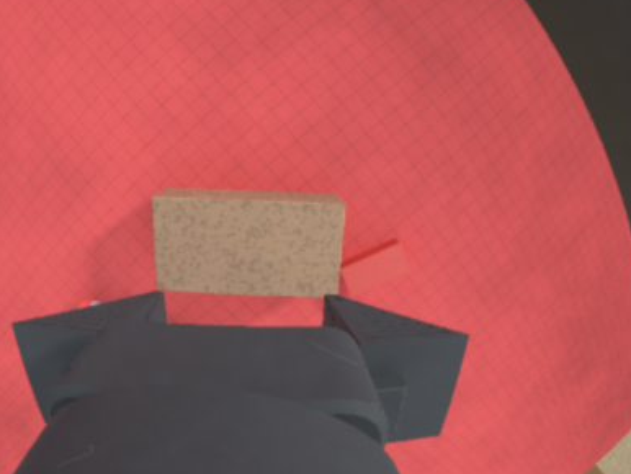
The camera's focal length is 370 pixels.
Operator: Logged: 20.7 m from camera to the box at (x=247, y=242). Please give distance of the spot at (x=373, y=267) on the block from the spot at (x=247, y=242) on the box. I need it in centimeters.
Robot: 8.6 centimetres.
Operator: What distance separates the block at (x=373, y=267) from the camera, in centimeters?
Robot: 24.3 centimetres.
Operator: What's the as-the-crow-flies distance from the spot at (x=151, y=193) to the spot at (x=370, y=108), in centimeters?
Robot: 15.1 centimetres.
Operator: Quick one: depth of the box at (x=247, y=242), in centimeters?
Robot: About 20.7 centimetres, going by the photo. Is 20.7 m a typo?
